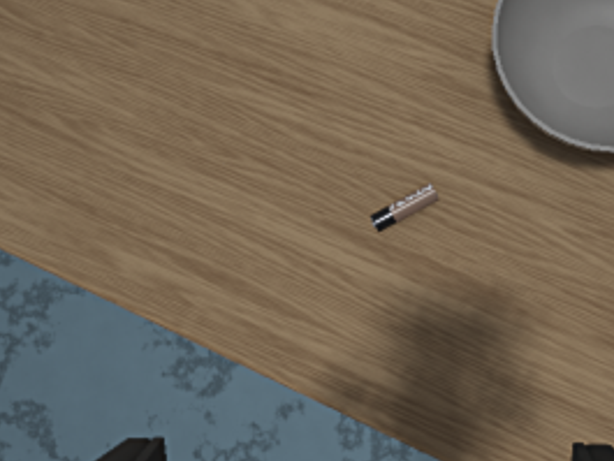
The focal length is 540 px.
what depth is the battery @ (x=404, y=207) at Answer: Along the camera's viewing axis, the battery @ (x=404, y=207) is 0.382 m out.
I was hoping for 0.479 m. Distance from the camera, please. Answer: The battery @ (x=404, y=207) has a depth from the camera of 0.382 m.
